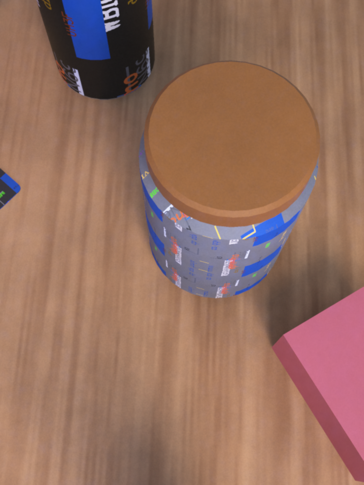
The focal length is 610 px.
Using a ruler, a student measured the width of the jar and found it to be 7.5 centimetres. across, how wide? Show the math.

Actual span = 7.5 cm, as given
There's nothing to calculate: the width is 7.5 cm.
